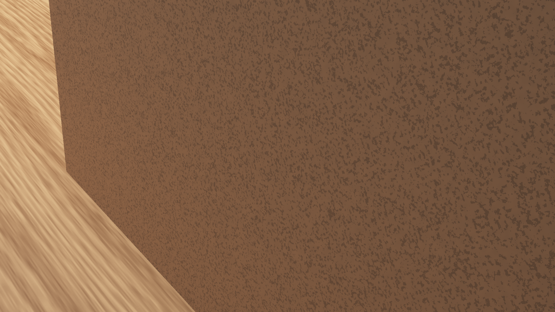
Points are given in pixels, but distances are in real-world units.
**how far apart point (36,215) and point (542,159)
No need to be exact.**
About 23 centimetres.

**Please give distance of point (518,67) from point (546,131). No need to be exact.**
About 1 centimetre.

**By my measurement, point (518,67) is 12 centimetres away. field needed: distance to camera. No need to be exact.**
12 centimetres.

